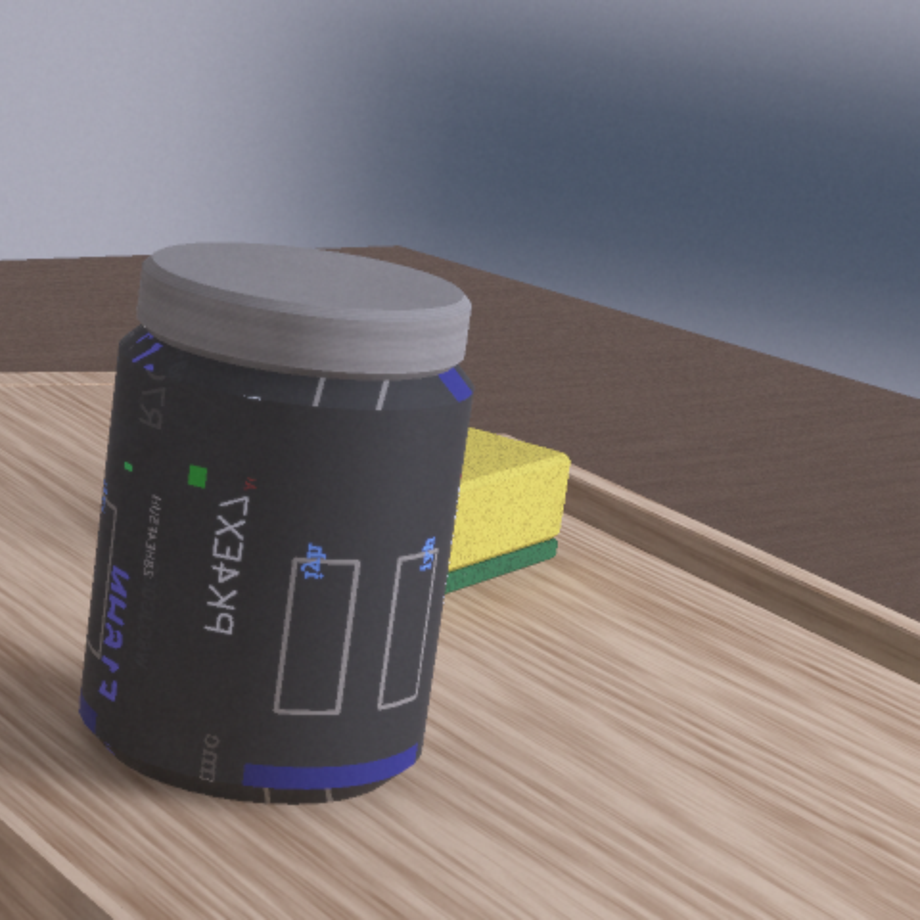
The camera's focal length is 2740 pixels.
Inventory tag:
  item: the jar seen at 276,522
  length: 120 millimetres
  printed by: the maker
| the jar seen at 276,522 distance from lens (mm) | 546 |
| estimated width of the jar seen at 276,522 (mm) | 73 |
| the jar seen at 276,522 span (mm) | 120 |
